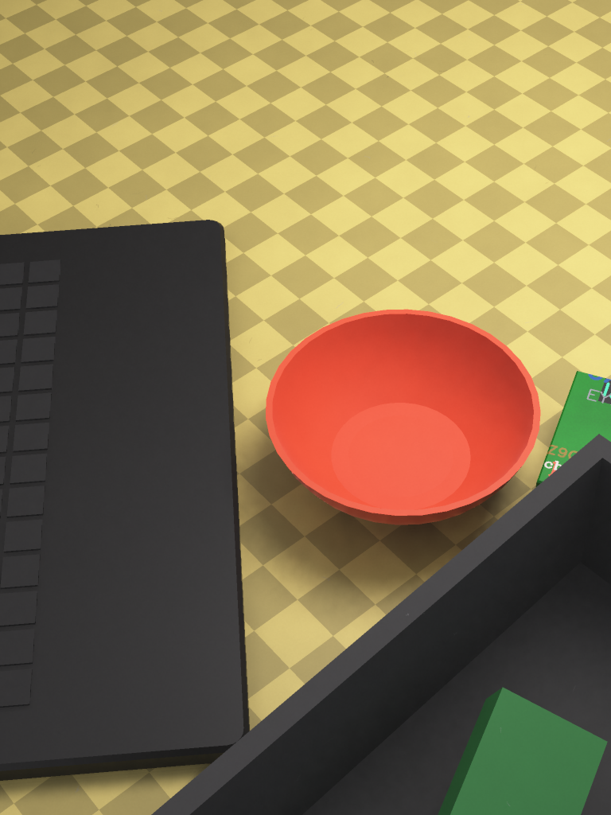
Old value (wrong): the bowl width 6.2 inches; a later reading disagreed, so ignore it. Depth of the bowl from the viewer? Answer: Somewhere near 25.3 inches.
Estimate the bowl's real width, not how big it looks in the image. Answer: Just about 4.8 inches.
